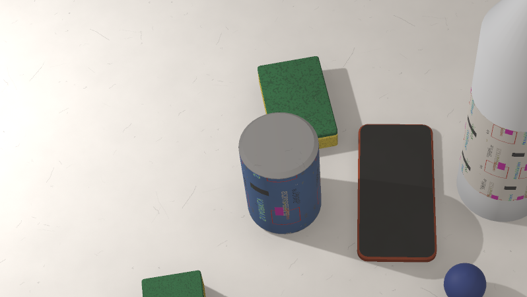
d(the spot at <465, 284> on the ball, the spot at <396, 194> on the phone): 13 cm.
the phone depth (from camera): 105 cm.
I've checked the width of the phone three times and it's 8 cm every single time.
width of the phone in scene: 8 cm.
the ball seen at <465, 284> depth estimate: 100 cm.
